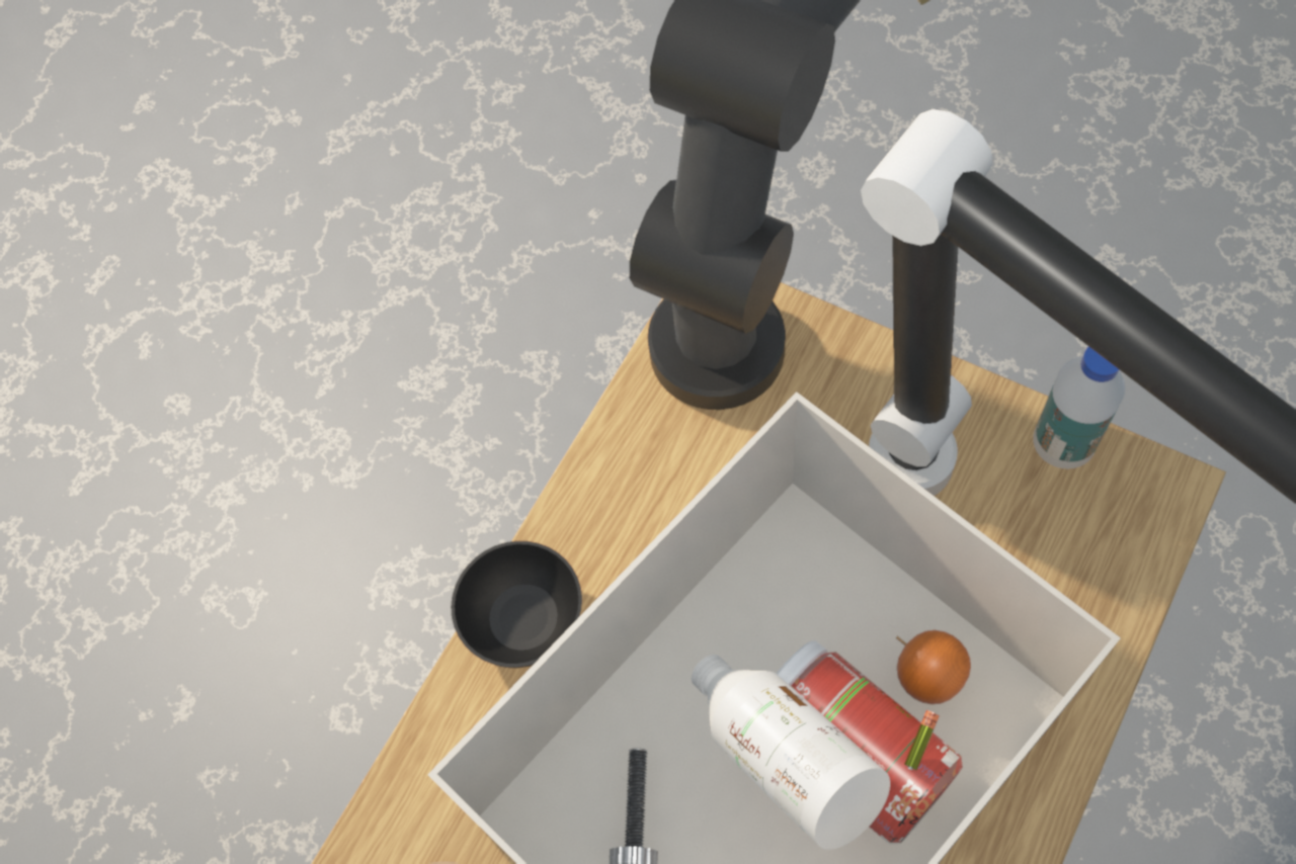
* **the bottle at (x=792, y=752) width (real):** 0.07 m
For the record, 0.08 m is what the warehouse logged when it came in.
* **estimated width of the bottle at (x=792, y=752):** 0.08 m
